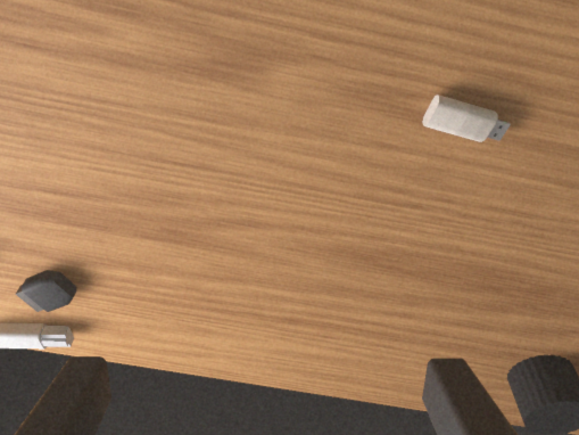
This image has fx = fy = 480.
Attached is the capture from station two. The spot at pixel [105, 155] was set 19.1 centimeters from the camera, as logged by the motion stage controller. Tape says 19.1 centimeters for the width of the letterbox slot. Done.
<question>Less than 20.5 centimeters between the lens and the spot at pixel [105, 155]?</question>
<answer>yes</answer>
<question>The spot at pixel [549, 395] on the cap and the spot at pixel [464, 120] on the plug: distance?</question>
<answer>16.5 centimeters</answer>
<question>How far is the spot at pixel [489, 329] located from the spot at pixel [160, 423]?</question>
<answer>189.3 centimeters</answer>
